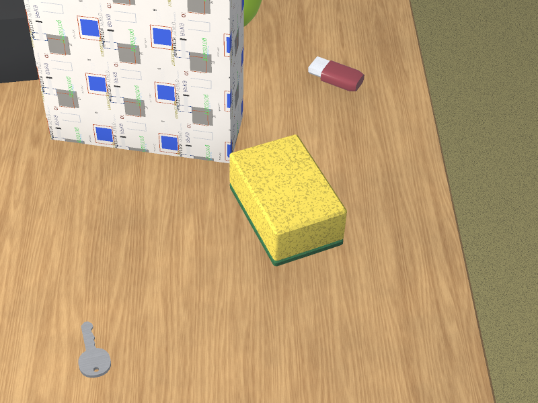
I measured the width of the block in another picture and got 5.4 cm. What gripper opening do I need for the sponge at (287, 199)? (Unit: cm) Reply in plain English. Probably around 7 cm.
